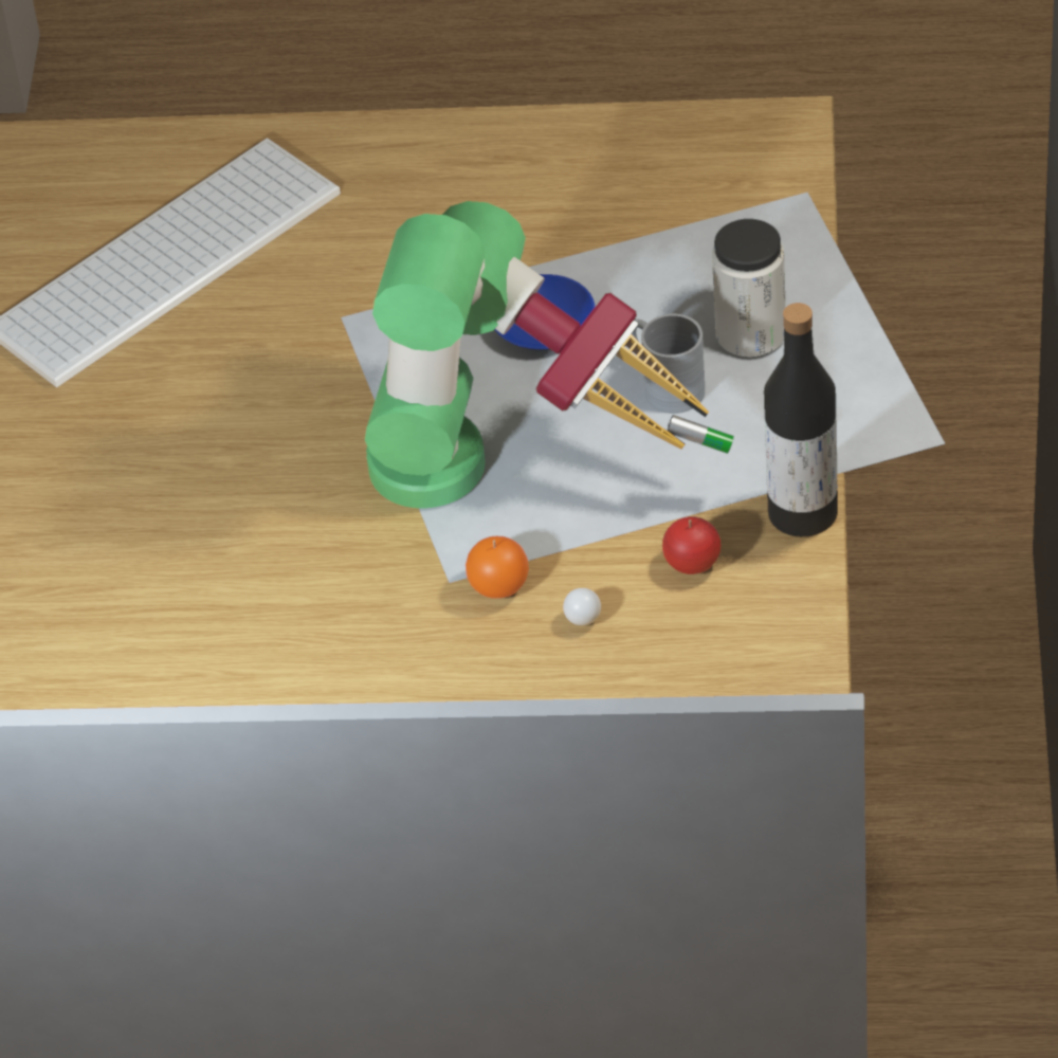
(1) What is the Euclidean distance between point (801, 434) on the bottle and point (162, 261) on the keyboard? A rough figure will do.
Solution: Close to 3 ft.
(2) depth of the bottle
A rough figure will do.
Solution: I'd say 13 ft.
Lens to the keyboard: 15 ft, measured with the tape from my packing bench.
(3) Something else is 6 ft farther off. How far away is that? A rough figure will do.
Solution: That comes to 21 ft.
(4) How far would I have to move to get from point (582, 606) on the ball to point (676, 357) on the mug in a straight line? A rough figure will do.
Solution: Straight line: 1 ft.
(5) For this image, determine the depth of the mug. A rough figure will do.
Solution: 14 ft.
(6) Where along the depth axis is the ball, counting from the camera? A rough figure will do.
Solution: That's 14 ft.
